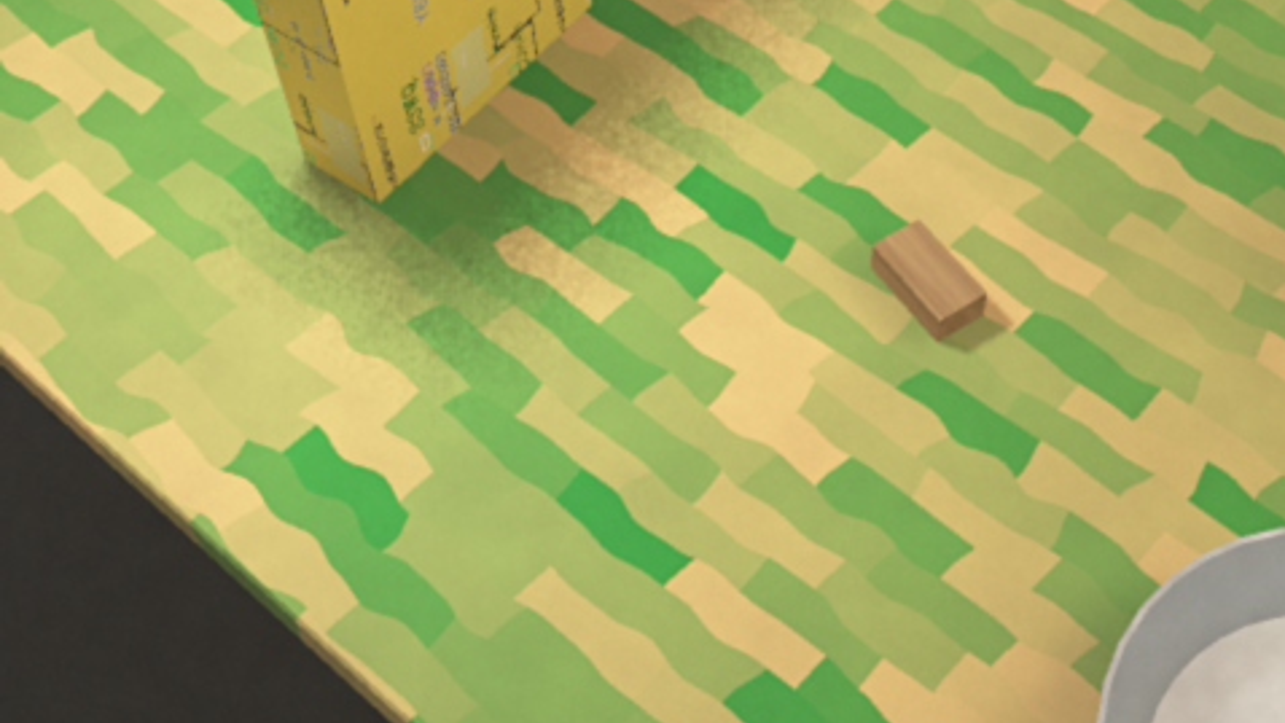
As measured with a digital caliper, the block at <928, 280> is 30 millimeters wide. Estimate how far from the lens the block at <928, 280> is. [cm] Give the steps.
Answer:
Real size ≈ 3.0 cm (as stated)
Edges: (902, 303), (952, 258)
Apparent size = sqrt((952 - 902)^2 + (303 - 258)^2) = 67 px
Focal length ≈ 1770 px
Depth = focal length * real size / apparent size = 1770 * 3.0 / 67 = 79.3 cm
